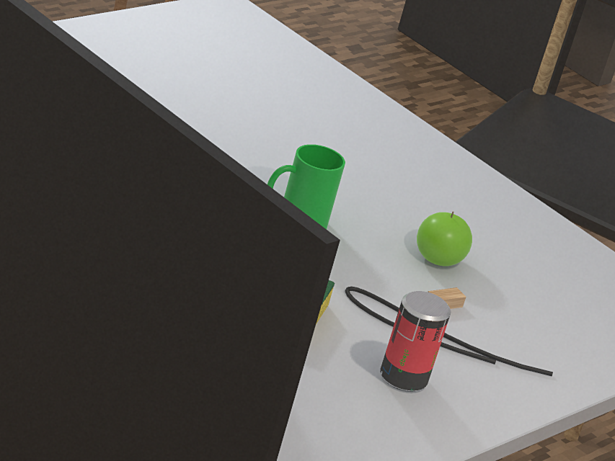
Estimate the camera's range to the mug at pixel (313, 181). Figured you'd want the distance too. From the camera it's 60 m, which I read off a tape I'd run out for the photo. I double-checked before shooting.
I think there's been a mix-up: it looks like 2.88 m, not 60 m.
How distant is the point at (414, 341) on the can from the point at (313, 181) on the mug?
The distance is about 0.38 m.
